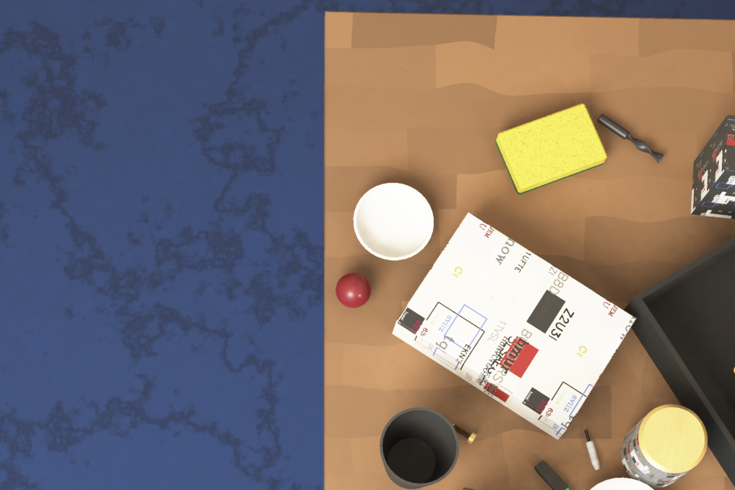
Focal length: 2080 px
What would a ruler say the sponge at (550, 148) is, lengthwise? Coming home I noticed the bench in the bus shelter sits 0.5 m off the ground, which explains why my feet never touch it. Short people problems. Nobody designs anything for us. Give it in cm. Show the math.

Depth ~ 236.4 cm
Edges: (505, 165), (596, 132)
Span in pixels = sqrt((596 - 505)**2 + (165 - 132)**2) = 97 px
Physical span = depth * span in pixels / focal length = 236.4 * 97 / 2080 = 11.0 cm
